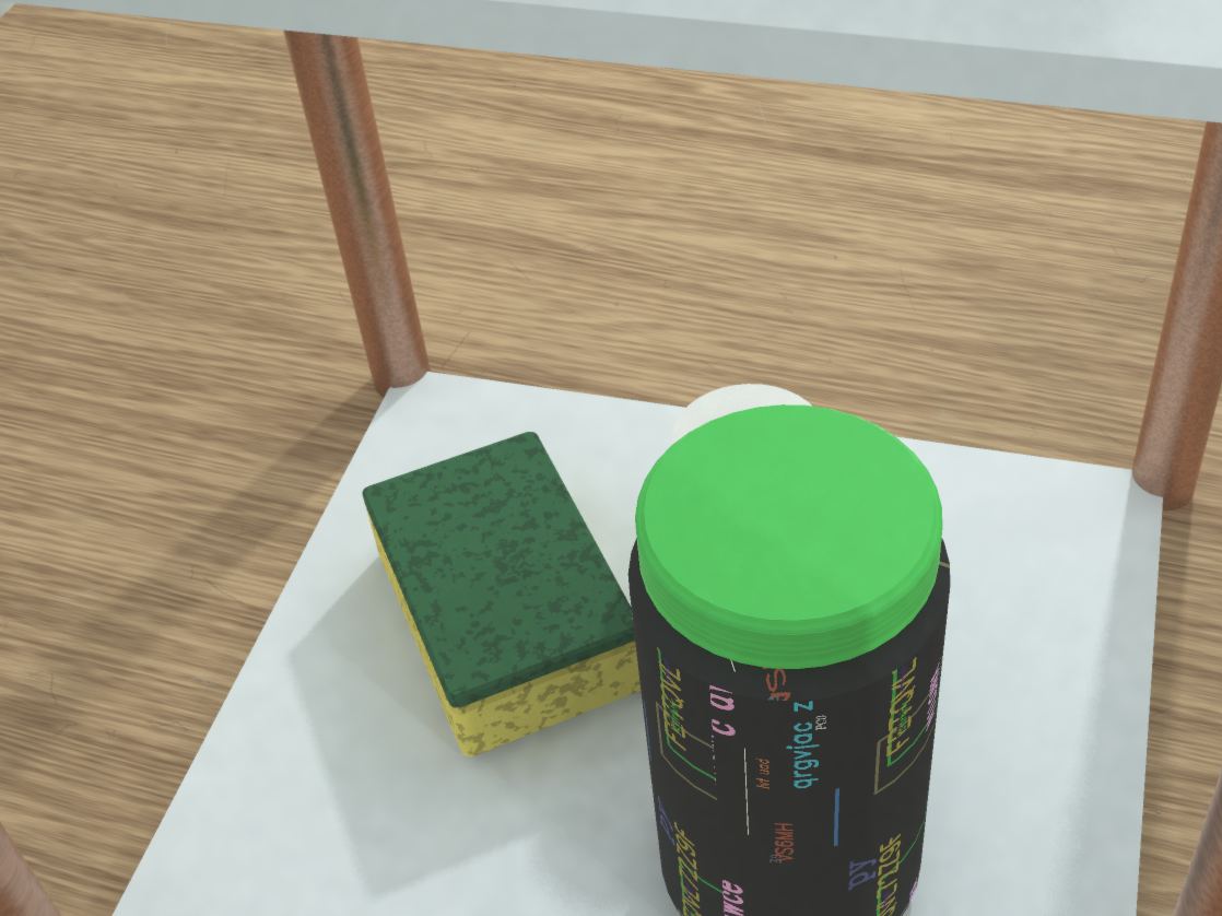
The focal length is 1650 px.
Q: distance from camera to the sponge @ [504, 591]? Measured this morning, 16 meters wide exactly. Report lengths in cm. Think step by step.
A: 16 meters can't be right, so I'll go by the picture.
True size ≈ 5.8 cm
Opposite edges: (410, 627), (599, 548)
Size in the image = √((599 − 410)² + (627 − 548)²) = 205 px
Distance = focal length × true size / size in the image = 1650 × 5.8 / 205 = 46.7 cm
